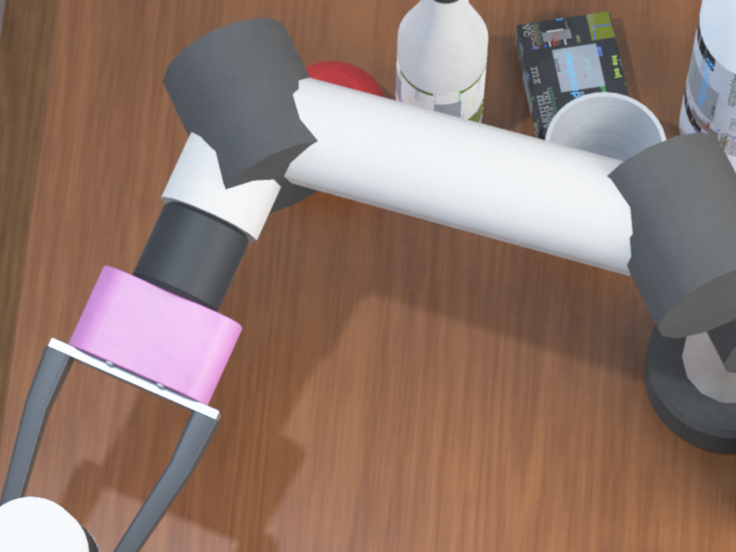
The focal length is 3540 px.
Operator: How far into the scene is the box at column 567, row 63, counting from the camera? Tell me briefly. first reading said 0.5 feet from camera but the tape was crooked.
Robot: Maybe 8.1 feet.
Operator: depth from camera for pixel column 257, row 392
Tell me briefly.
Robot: Around 7.8 feet.
